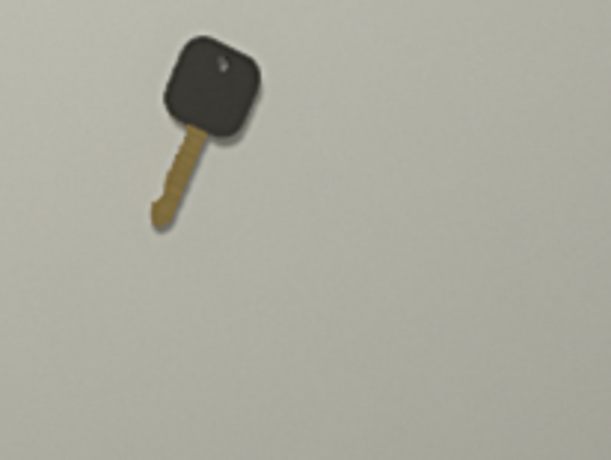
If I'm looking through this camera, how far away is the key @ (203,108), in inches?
The key @ (203,108) sits 11 inches from the camera.
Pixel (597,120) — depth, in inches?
Pixel (597,120) is at a depth of 13 inches.
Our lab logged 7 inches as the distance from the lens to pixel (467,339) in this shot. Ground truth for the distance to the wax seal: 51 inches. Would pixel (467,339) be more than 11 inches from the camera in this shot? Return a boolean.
false
